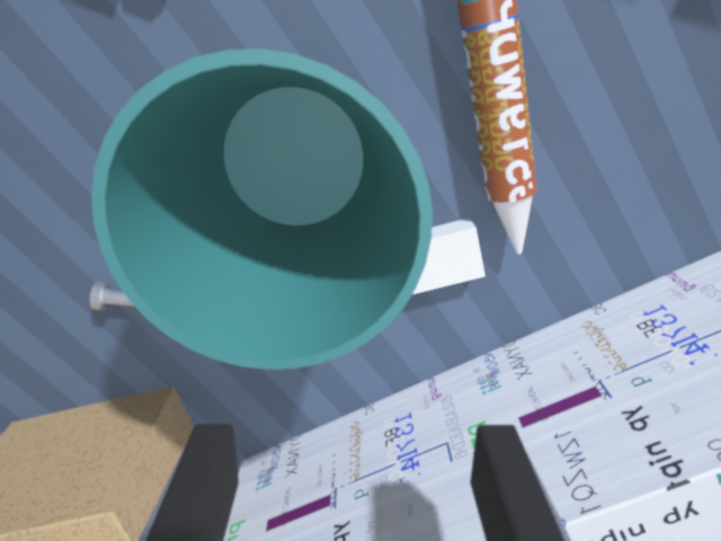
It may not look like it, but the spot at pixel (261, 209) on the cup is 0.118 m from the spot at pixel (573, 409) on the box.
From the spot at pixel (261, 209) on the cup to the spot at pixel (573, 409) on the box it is 0.118 m.
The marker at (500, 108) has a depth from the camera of 0.15 m.
